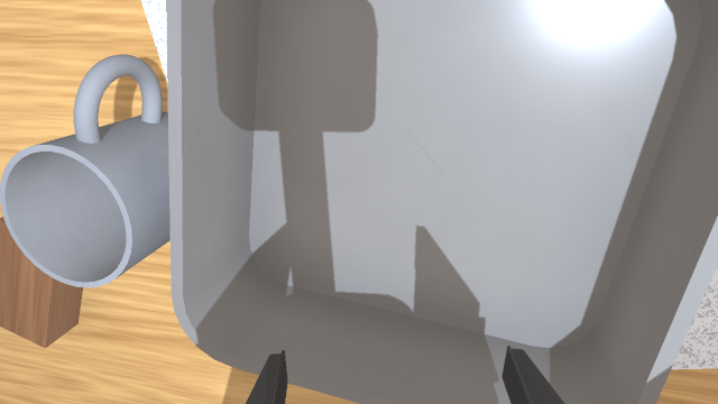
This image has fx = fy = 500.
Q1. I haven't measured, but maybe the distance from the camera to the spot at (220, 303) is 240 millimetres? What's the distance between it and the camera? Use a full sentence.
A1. The distance between the lens and the spot at (220, 303) is 267 millimetres.

